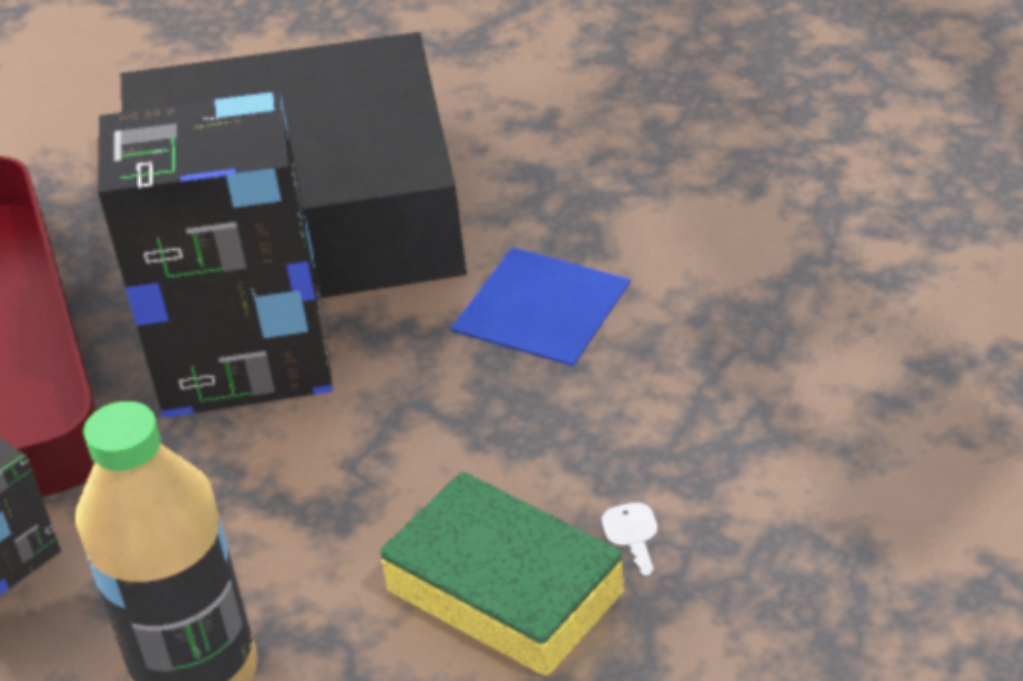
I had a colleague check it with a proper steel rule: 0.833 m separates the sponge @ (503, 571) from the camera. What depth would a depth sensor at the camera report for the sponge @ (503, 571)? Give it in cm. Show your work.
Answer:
Distance from the camera ≈ 83.3 cm, as given
Answer: 83.3 cm
